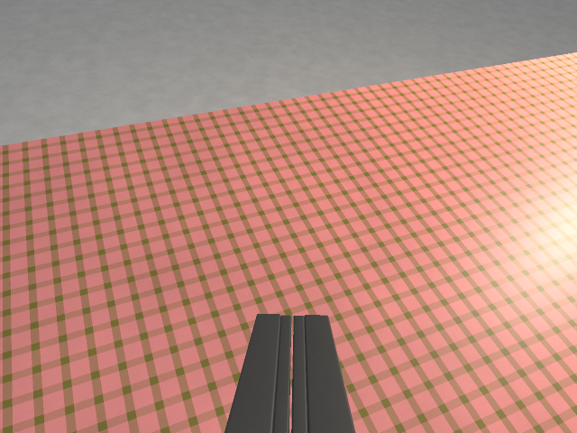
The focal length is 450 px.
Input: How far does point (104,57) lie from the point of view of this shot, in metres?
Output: approximately 1.854m
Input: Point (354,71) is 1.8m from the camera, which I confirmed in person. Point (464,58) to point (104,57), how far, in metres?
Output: approximately 1.486m
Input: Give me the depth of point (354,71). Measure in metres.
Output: 1.8m
